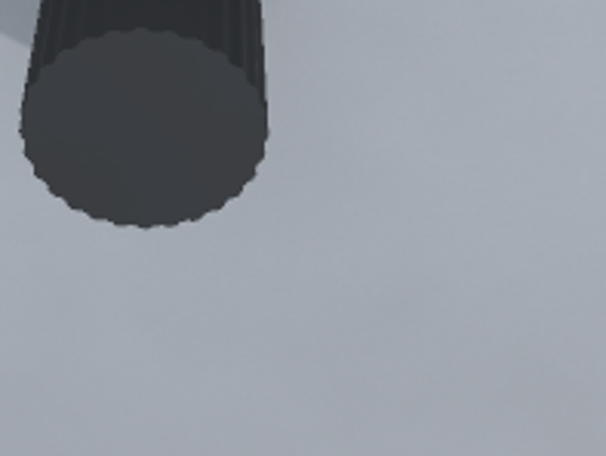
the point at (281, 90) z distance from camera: 0.204 metres.
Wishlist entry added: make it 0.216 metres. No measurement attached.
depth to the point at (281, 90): 0.204 metres.
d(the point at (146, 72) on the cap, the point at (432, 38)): 0.051 metres.
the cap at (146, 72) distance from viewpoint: 0.165 metres.
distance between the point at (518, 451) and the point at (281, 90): 0.09 metres.
